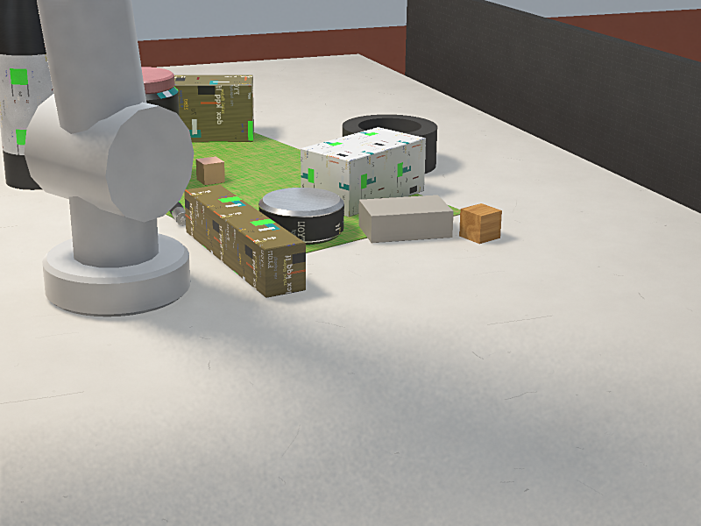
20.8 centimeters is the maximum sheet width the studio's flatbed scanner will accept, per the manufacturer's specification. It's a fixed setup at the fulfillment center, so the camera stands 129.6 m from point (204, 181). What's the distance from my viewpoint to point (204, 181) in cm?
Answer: Roughly 129.6 centimeters. The 129.6 m figure must have the wrong number or unit.
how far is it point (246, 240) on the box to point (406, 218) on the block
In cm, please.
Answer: 18.7 centimeters
